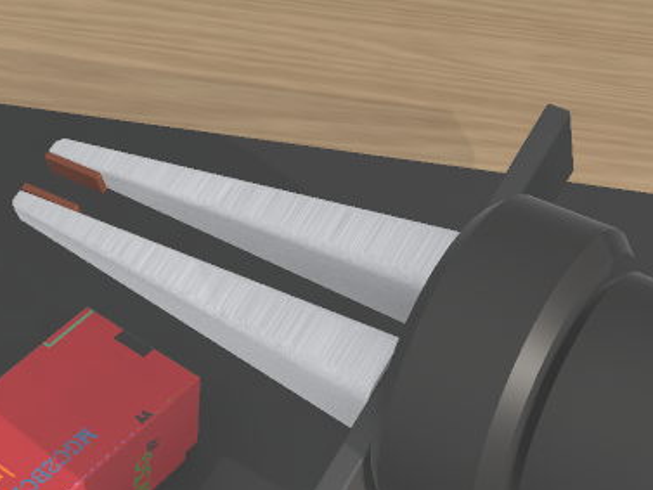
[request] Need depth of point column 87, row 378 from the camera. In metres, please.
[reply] 0.579 m
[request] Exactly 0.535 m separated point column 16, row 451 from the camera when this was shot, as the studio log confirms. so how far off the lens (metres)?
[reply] 0.535 m
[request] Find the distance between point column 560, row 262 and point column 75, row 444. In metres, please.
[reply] 0.228 m
